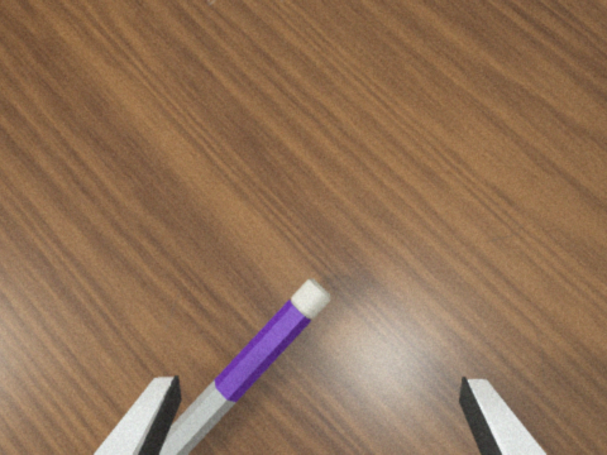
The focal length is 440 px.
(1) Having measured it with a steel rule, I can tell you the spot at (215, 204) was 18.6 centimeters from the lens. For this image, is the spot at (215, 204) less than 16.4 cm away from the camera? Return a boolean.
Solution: false
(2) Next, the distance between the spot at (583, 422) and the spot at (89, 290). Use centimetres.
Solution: 20 cm
